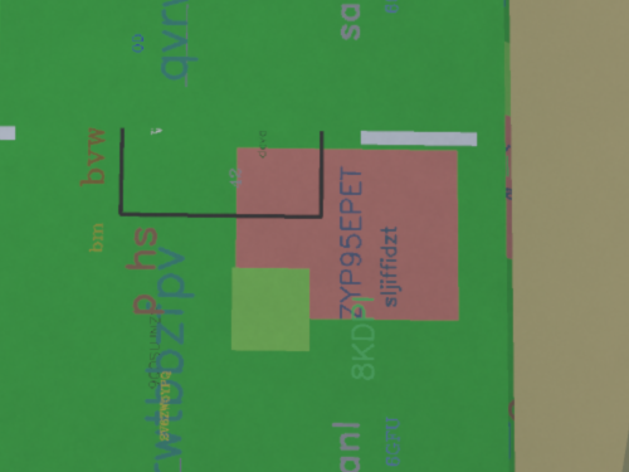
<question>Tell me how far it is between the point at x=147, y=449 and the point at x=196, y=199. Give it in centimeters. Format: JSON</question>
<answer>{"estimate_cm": 3}</answer>
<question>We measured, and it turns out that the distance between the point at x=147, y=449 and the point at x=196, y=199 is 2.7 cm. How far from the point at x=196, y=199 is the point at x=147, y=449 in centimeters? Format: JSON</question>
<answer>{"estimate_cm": 2.7}</answer>
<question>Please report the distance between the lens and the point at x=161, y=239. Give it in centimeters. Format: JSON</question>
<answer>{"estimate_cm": 25.6}</answer>
